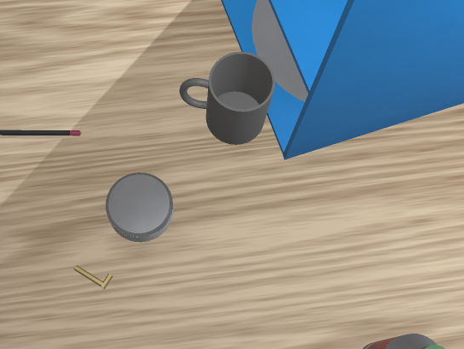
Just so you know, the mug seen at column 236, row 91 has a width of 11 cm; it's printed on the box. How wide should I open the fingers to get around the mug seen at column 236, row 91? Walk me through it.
Actual span ≈ 11.0 cm (from the question)
So the width is 11.0 cm.
